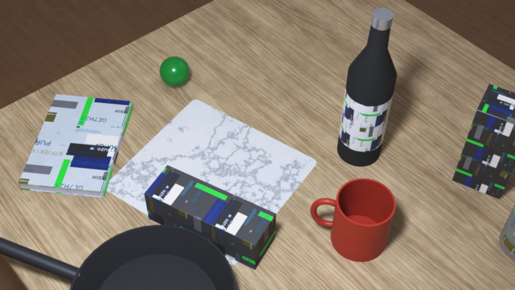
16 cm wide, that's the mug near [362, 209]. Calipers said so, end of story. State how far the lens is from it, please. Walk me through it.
Actual size ~ 16.0 cm (as stated)
Endpoints: (331, 240), (393, 195)
Apparent size = sqrt((393 - 331)**2 + (240 - 195)**2) = 77 px
Focal length ~ 710 px
Depth = focal length * actual size / apparent size = 710 * 16.0 / 77 = 147.5 cm
